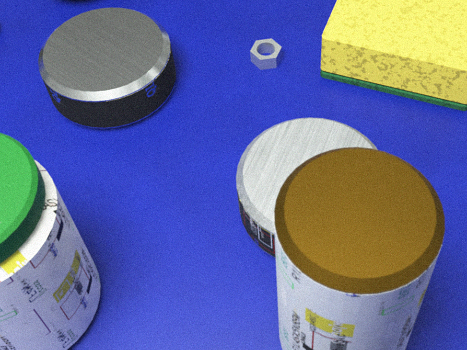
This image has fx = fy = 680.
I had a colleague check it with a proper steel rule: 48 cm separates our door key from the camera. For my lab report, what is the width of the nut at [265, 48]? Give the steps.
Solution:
Distance ≈ 46.8 cm
Endpoints: (250, 56), (281, 52)
Apparent span = √((281 - 250)² + (56 - 52)²) = 31 px
Real span = distance × apparent span / focal length = 46.8 × 31 / 680 = 2.1 cm
